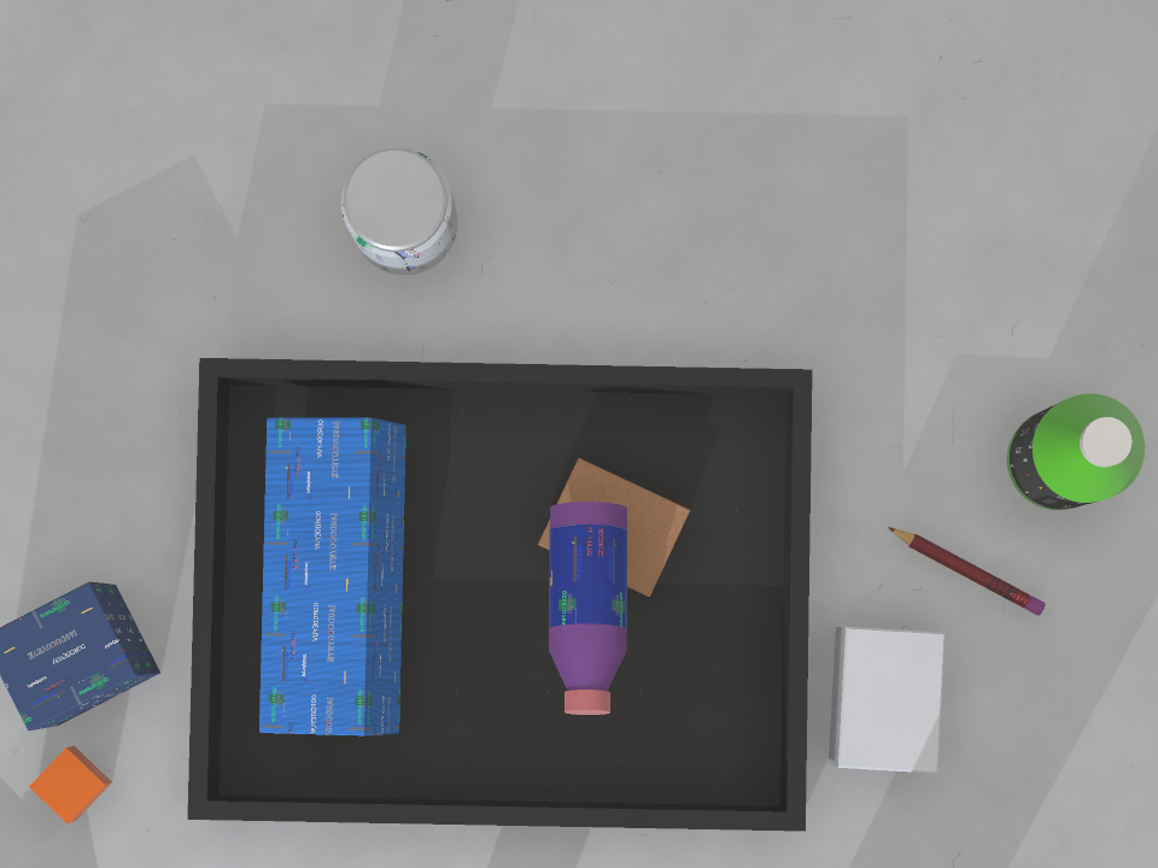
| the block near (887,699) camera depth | 2.13 m |
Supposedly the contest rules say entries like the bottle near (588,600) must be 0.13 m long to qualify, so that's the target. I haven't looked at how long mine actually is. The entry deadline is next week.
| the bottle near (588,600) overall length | 0.14 m |
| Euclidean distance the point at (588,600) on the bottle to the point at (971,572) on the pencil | 0.27 m |
